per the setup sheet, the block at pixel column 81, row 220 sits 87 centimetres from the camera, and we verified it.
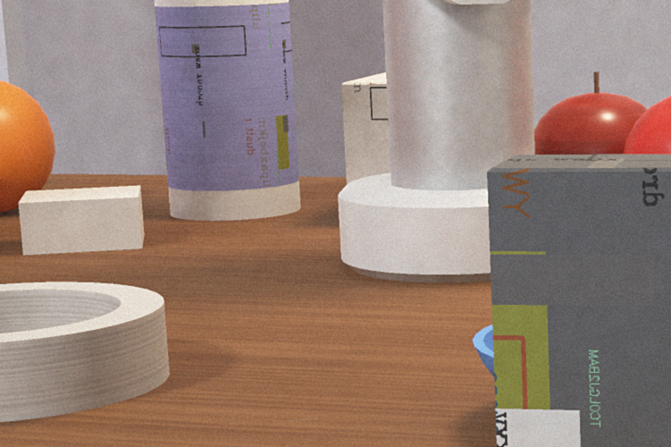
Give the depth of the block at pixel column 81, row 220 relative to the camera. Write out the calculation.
Distance ≈ 87.0 cm (your figure)
So the depth is 87.0 cm.
